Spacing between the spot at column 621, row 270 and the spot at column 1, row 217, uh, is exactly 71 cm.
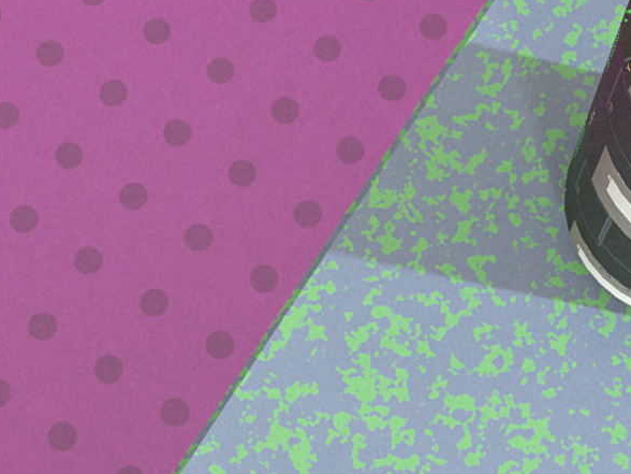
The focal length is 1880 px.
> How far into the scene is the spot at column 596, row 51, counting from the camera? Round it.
49 cm
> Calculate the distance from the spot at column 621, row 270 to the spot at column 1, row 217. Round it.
71 cm
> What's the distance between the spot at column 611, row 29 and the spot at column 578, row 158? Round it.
6 cm
